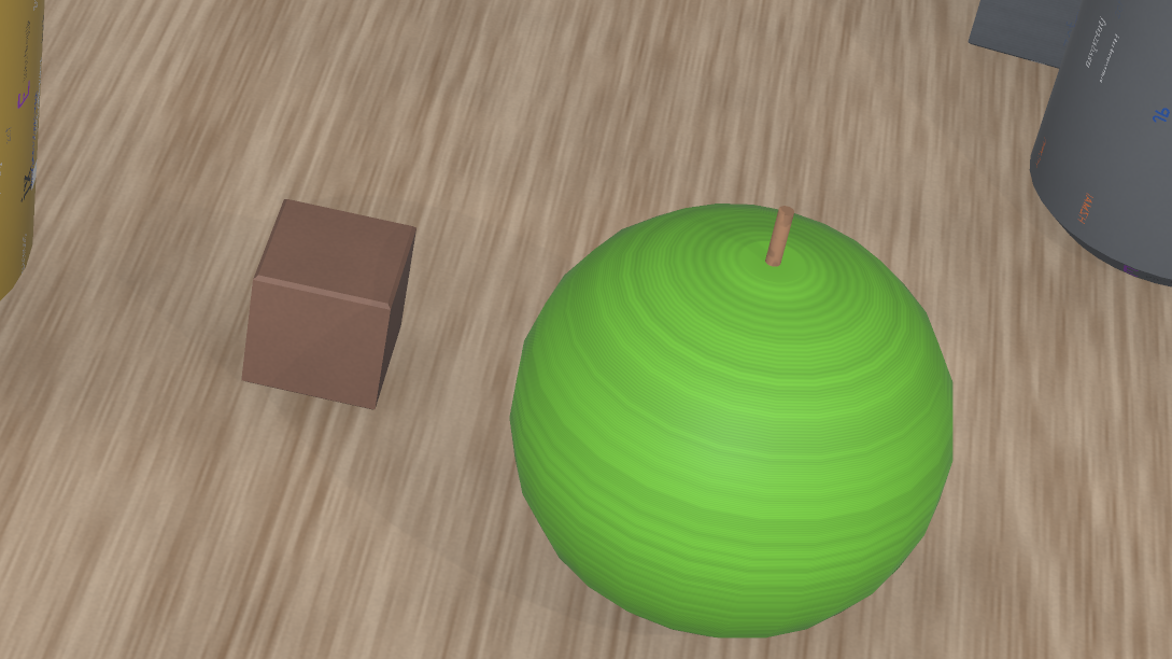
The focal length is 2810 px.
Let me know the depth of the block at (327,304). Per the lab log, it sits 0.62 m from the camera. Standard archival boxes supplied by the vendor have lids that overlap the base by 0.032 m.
0.62 m
